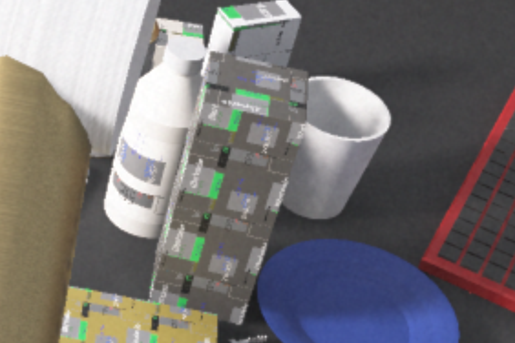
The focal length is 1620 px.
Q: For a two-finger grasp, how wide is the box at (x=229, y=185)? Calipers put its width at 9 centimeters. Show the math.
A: True span = 9.0 cm (as stated)
Answer: 9.0 cm
